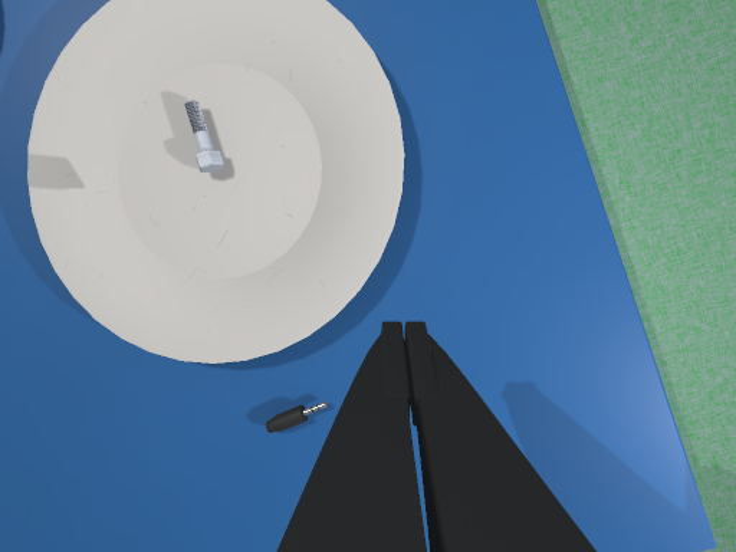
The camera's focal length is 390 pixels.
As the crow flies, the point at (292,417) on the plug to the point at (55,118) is 21.5 centimetres.
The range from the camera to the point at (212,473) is 23.1 centimetres.
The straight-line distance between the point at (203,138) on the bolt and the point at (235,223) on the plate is 4.8 centimetres.
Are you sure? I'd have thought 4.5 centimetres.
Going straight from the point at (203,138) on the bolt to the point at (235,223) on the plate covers 4.8 centimetres.
